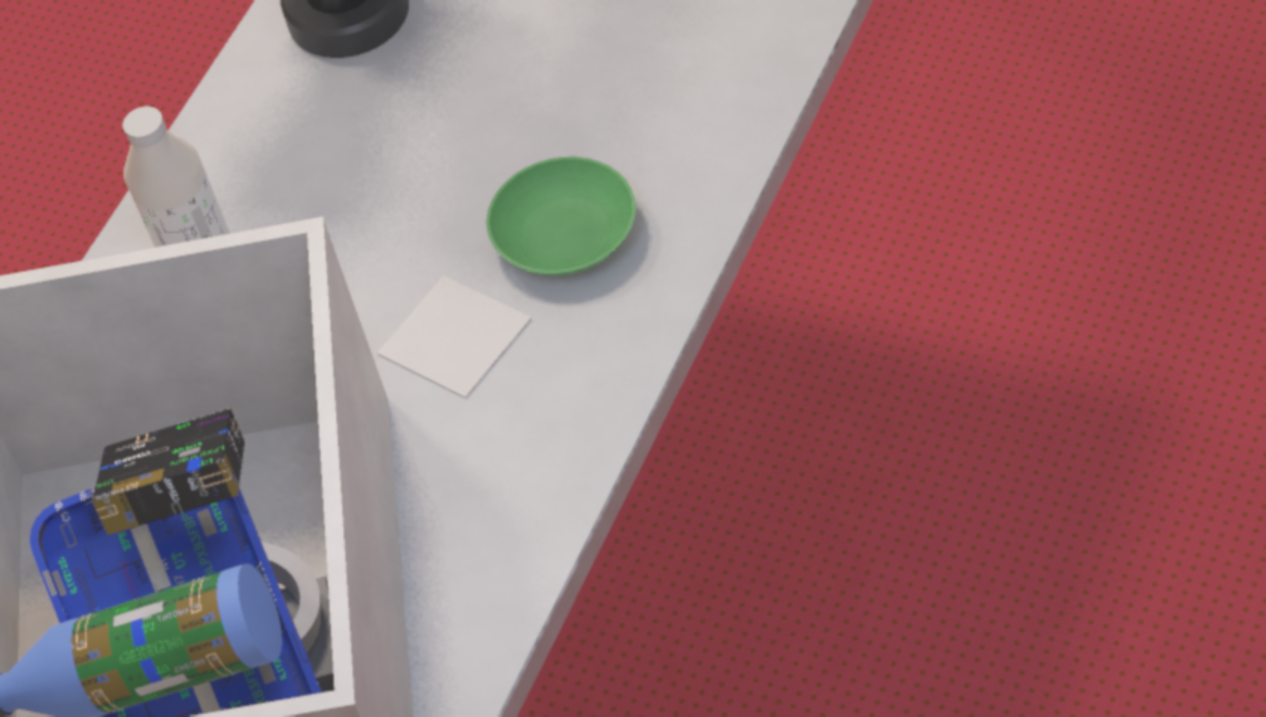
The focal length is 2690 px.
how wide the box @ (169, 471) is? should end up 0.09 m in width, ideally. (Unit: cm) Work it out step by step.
Depth ≈ 181.2 cm
Opposite edges: (93, 494), (243, 449)
Size in pixels = √((243 - 93)² + (494 - 449)²) = 157 px
Real size = depth × size in pixels / focal length = 181.2 × 157 / 2690 = 10.6 cm
